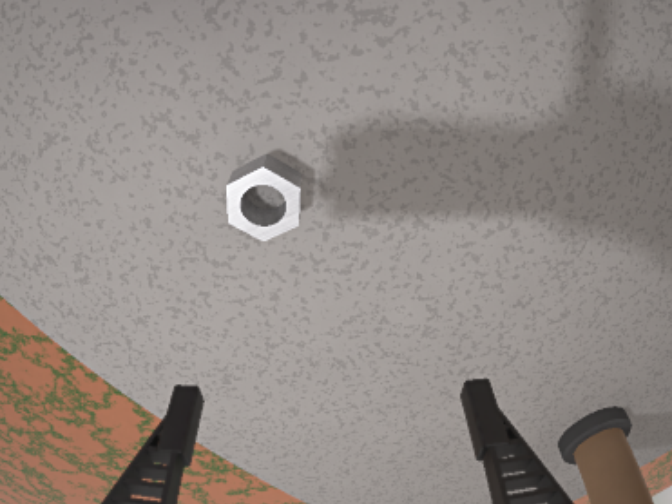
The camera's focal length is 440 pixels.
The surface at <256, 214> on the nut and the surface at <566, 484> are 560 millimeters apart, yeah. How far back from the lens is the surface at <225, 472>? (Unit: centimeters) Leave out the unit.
200.4
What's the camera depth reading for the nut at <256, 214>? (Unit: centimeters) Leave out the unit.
24.1
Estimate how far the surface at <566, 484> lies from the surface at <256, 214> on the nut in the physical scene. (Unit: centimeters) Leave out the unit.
56
